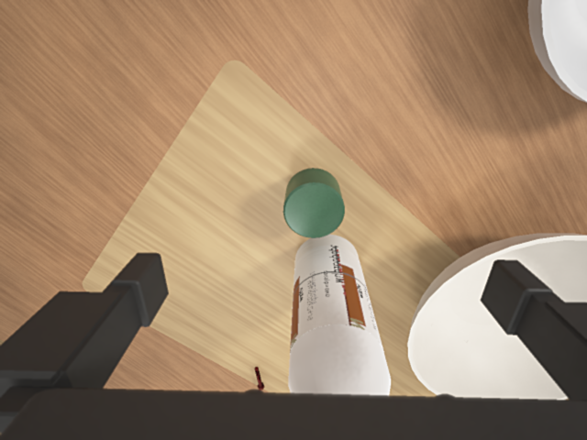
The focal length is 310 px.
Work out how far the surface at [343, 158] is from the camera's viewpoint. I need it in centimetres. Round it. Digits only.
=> 20
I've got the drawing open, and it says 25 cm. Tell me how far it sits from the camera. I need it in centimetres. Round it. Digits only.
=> 25
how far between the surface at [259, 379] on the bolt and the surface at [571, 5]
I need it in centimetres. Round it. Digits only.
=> 44
